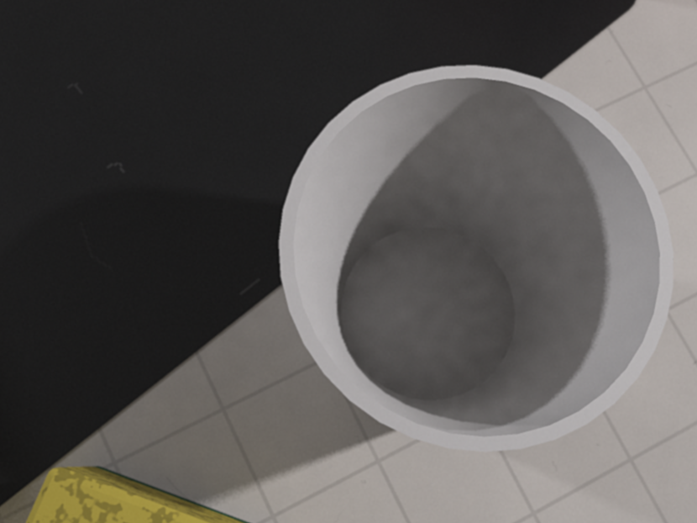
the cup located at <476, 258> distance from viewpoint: 243 millimetres
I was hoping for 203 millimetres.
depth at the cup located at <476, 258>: 243 millimetres
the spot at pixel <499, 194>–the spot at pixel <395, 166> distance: 32 millimetres
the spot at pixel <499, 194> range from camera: 218 millimetres
